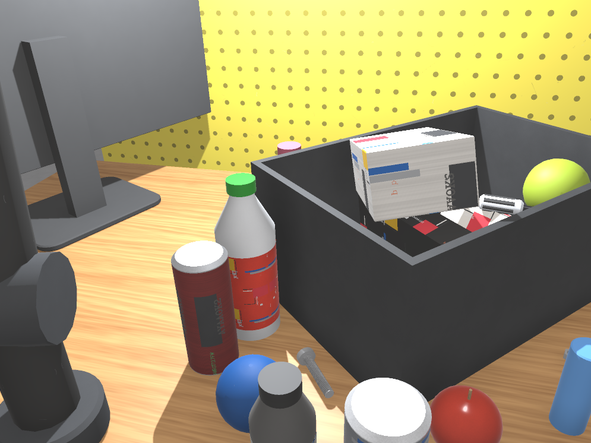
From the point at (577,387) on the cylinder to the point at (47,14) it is 78.8 centimeters.
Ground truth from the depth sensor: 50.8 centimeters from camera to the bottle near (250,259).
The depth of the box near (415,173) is 45.5 centimeters.
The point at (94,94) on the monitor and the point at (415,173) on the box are 57.8 centimeters apart.
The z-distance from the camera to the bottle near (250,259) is 50.8 centimeters.
